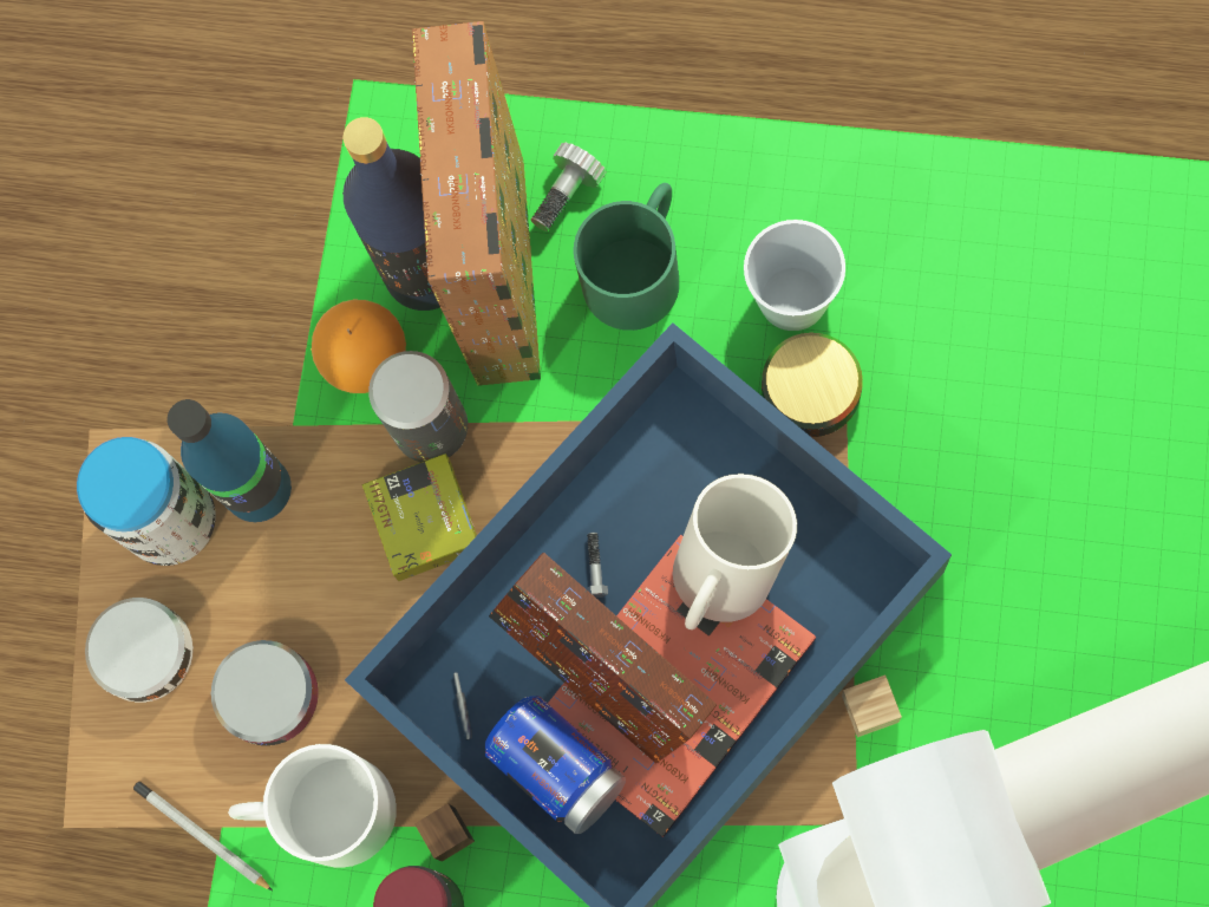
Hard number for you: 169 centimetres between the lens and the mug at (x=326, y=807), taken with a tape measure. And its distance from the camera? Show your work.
Distance: about 169.0 cm (given)
Answer: 169.0 cm
